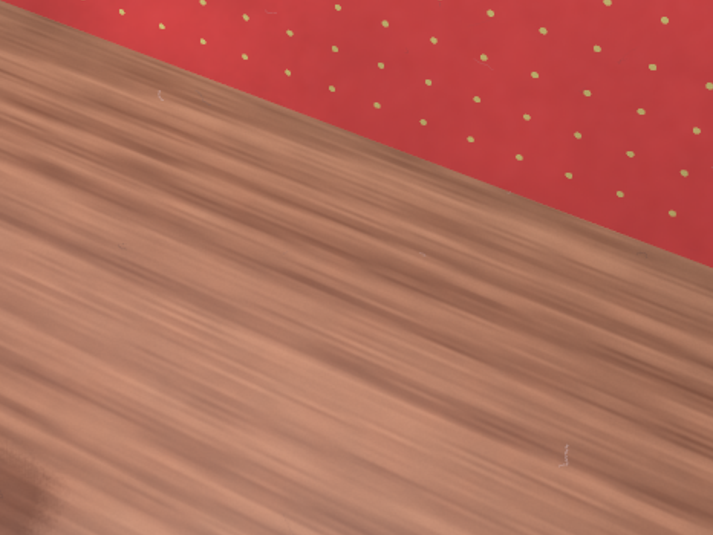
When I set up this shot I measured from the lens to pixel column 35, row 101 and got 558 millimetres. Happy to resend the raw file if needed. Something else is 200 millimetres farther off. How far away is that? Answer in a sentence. It works out to 758 millimetres.
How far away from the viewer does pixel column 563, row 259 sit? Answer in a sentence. Pixel column 563, row 259 has a depth from the camera of 518 millimetres.
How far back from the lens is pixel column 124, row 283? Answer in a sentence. Pixel column 124, row 283 is at a depth of 495 millimetres.
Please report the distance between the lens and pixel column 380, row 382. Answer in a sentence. Pixel column 380, row 382 sits 473 millimetres from the camera.
